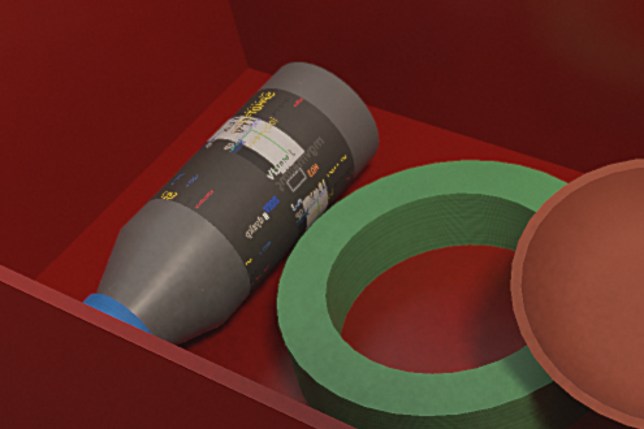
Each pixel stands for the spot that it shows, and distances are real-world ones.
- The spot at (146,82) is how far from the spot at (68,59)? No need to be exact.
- Roughly 4 cm
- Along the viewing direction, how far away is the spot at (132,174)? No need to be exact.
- Roughly 59 cm
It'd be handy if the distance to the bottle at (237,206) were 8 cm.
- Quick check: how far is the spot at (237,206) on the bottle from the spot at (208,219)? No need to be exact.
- Roughly 1 cm
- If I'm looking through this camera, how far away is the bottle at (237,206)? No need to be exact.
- Roughly 51 cm
